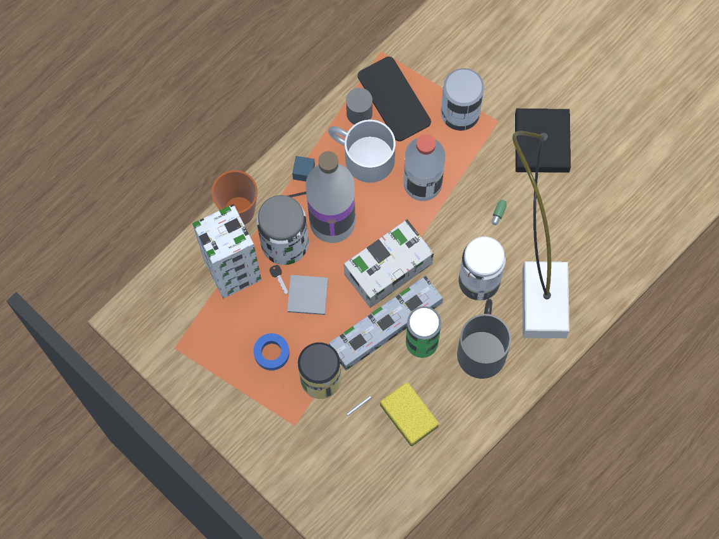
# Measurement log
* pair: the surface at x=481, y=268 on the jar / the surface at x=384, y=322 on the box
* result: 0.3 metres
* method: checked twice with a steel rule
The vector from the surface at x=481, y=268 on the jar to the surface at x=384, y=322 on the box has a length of 0.3 metres.
